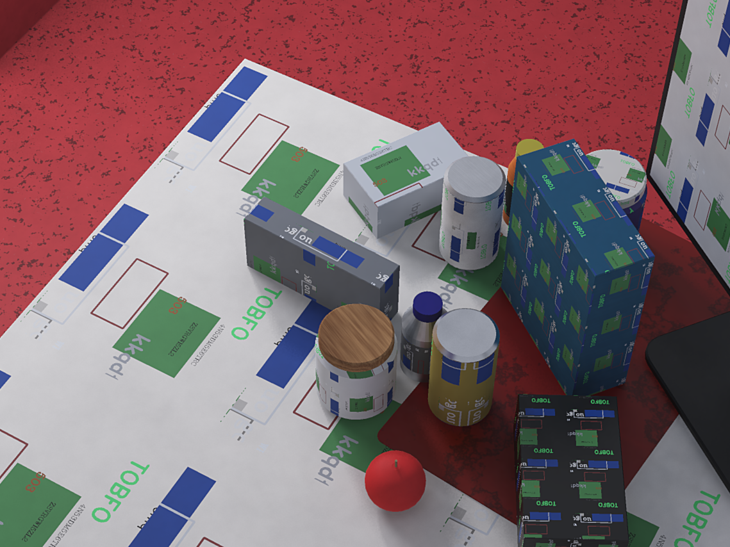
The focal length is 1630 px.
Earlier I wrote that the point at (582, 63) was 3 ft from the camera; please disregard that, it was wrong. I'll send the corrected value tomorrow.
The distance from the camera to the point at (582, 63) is 10 ft.
